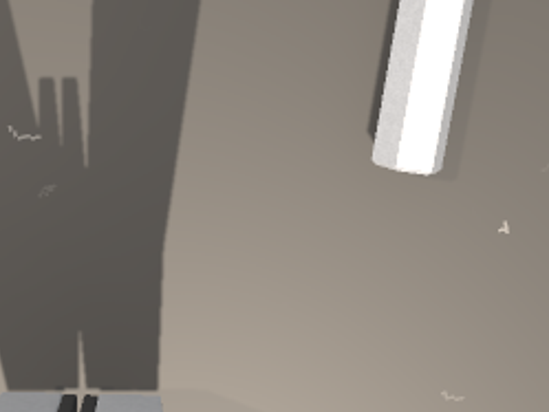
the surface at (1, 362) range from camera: 5.8 inches
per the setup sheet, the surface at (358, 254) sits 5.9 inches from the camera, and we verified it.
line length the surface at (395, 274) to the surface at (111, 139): 1.8 inches
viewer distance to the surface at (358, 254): 5.9 inches
